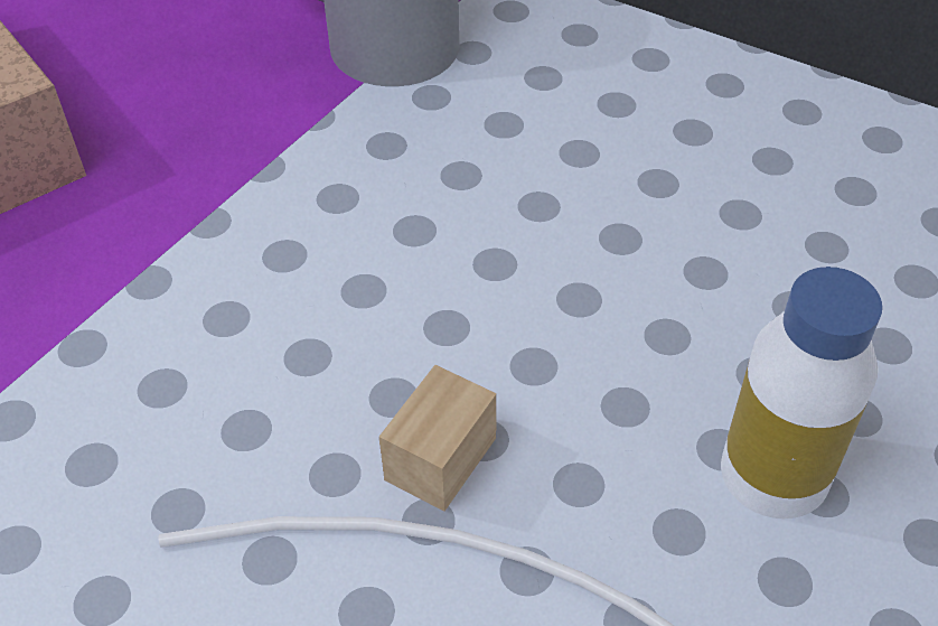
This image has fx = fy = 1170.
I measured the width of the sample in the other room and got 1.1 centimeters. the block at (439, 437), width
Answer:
Around 3.8 centimeters, I'd say.
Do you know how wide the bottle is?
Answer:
About 4.1 centimeters.
